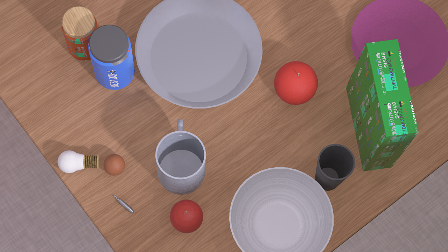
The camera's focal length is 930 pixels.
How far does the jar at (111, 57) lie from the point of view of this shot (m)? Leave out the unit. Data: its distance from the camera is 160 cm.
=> 1.6
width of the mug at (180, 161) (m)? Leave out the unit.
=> 0.1
